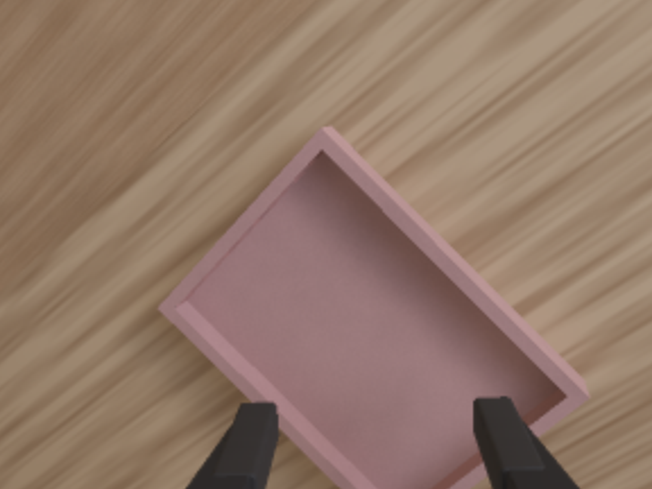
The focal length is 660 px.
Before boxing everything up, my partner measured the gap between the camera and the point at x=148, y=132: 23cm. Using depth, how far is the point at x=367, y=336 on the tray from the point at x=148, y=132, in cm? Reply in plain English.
I get 10cm.
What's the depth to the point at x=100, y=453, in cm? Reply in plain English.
That's 26cm.
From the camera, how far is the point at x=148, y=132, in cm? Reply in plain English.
The camera is 23cm from the point at x=148, y=132.
